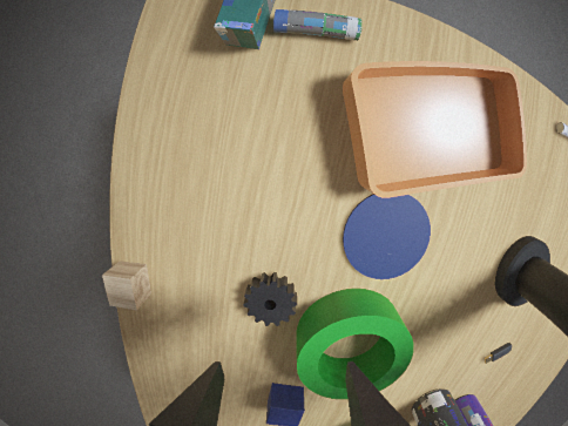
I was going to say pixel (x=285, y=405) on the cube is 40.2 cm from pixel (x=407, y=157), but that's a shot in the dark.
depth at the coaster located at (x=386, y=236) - 23.9 cm
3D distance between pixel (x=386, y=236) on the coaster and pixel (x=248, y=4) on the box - 22.6 cm
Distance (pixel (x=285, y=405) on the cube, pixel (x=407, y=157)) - 29.2 cm
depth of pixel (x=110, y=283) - 22.6 cm
